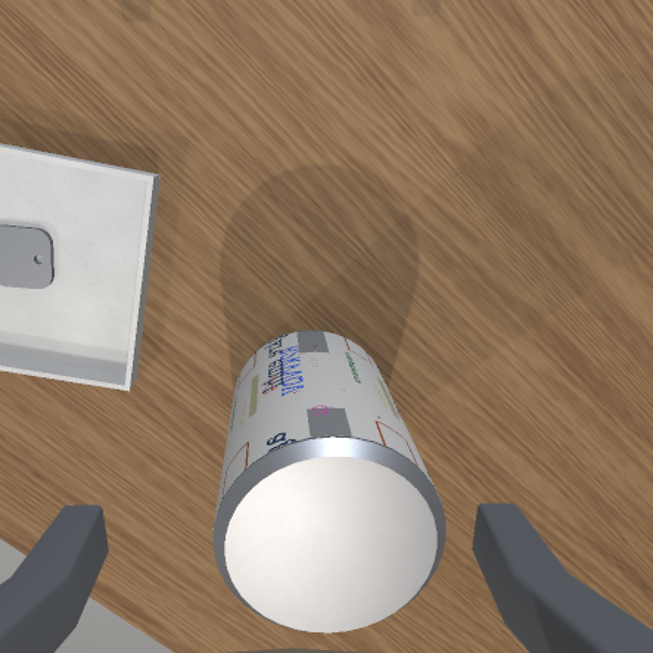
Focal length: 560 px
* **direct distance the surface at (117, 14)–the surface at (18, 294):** 125 millimetres
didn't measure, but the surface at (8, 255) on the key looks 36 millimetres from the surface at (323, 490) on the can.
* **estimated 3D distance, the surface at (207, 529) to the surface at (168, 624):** 68 millimetres
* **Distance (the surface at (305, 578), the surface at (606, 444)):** 198 millimetres
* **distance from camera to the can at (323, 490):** 166 millimetres
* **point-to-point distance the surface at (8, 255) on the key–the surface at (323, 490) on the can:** 174 millimetres
